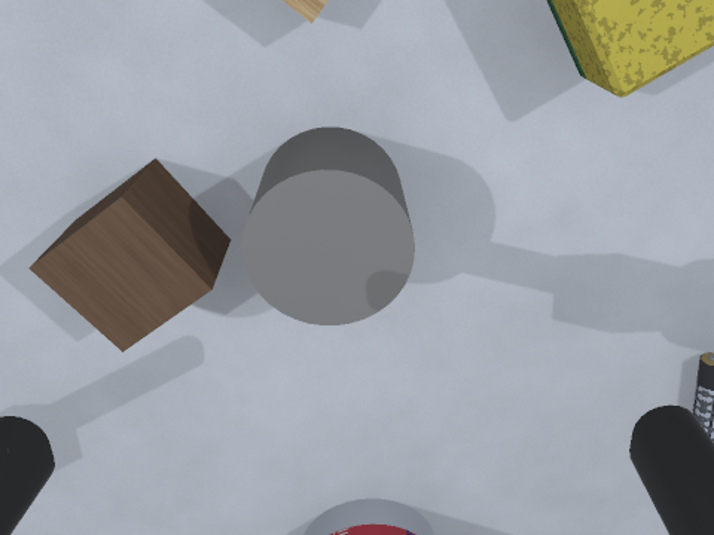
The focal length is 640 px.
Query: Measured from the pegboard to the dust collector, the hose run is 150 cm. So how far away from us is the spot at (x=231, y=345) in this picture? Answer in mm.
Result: 262 mm.
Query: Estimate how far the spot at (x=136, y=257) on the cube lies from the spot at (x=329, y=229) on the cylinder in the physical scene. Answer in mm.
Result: 61 mm.
